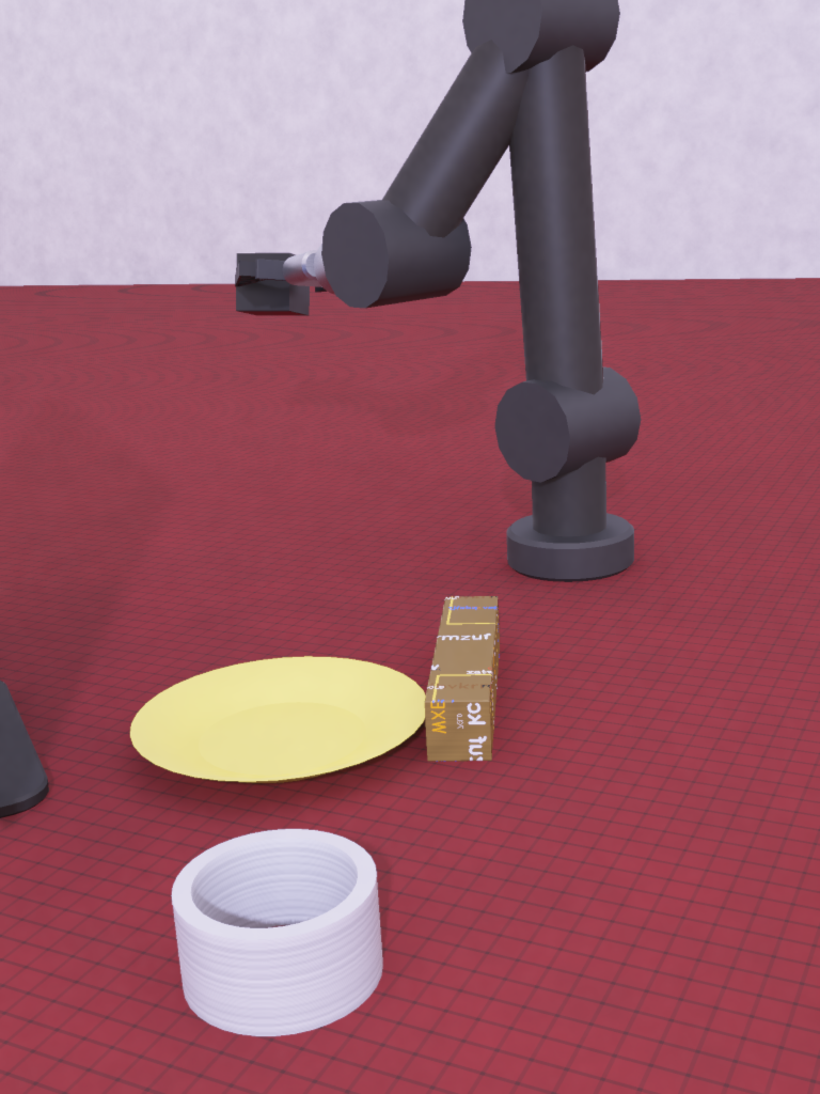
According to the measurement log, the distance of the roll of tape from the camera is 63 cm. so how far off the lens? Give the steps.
Distance = 63.0 cm (your figure)
Answer: 63.0 cm
